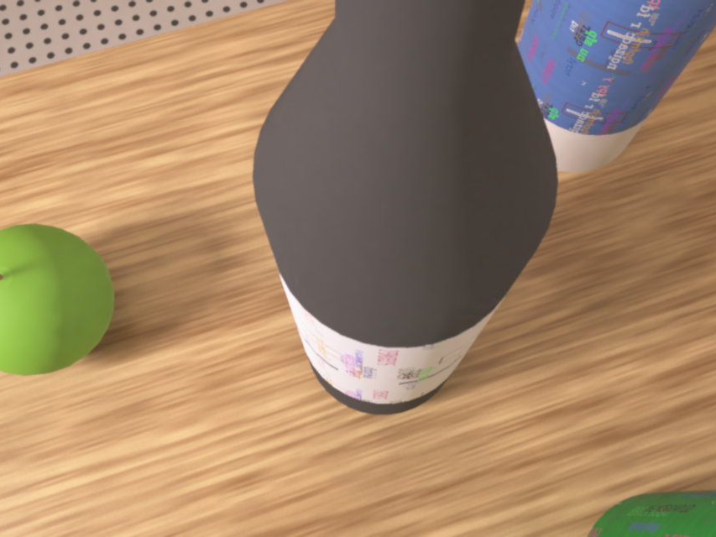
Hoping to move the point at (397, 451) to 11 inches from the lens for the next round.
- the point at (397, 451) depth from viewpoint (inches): 13
